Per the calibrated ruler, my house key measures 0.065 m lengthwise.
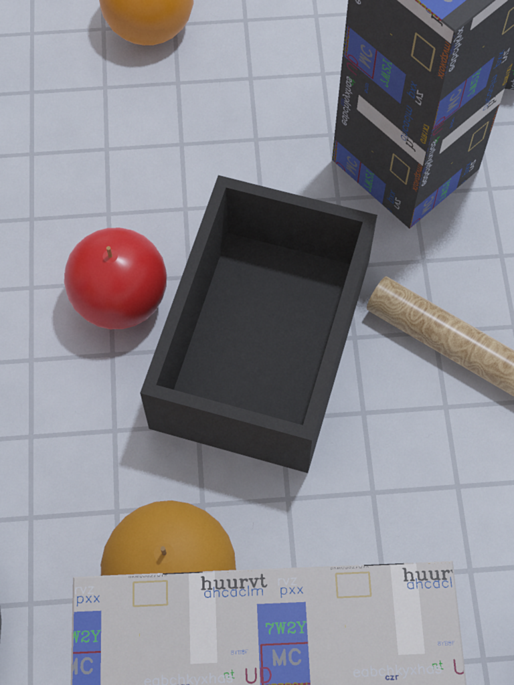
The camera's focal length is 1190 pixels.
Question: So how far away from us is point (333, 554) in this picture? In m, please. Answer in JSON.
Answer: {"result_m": 0.709}

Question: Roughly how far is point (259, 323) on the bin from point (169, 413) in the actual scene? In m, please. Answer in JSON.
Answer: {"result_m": 0.1}

